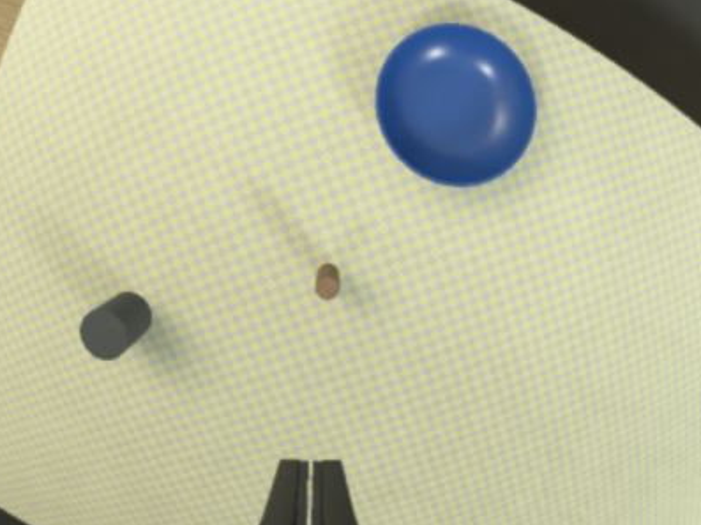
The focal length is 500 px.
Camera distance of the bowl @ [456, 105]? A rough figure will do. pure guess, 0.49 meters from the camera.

~0.38 meters.

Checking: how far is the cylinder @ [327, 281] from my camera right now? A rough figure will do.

~0.36 meters.

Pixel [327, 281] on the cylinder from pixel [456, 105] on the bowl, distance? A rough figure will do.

~0.18 meters.

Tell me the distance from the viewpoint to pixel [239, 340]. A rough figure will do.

~0.42 meters.

